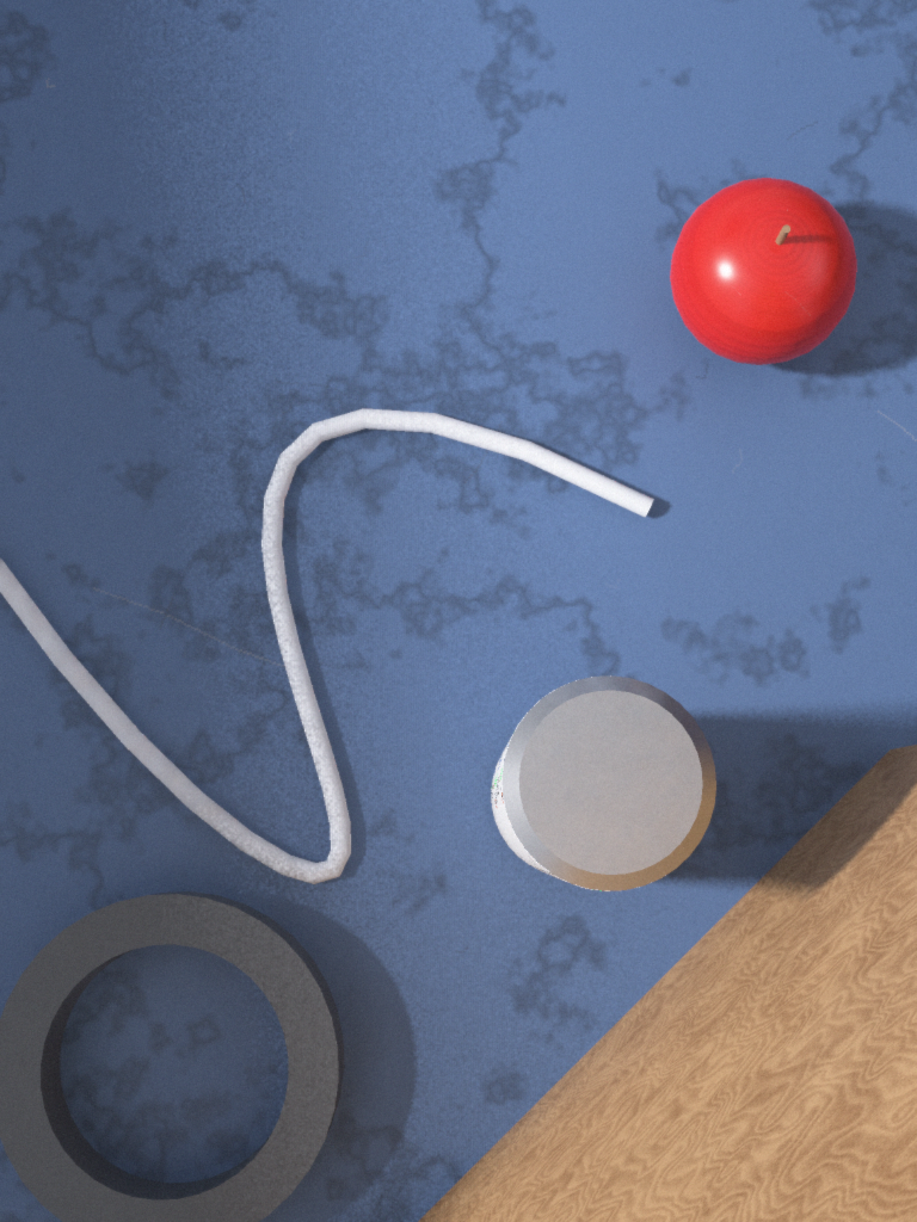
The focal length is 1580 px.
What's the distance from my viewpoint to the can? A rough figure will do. Approximately 39 centimetres.
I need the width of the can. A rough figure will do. Approximately 5 centimetres.
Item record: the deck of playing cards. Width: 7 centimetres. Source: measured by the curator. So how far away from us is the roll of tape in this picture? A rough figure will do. Approximately 48 centimetres.
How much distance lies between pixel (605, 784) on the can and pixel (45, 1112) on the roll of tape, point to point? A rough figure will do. Approximately 22 centimetres.
